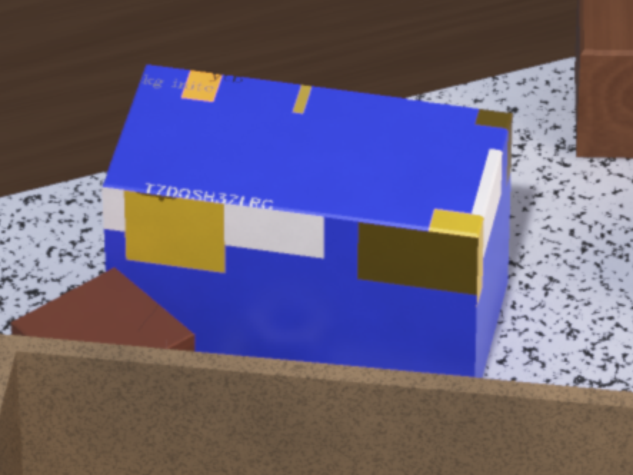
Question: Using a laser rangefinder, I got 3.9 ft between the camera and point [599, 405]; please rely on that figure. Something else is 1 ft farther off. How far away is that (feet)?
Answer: 4.9

